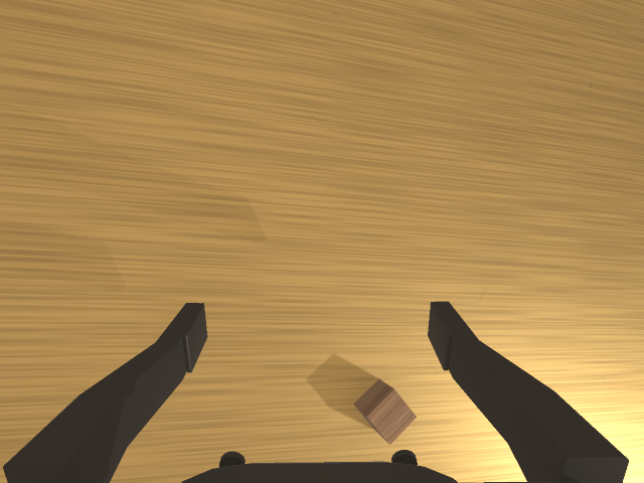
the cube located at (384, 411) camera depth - 20cm.
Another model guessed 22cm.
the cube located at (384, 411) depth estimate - 20cm.
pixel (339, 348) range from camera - 21cm.
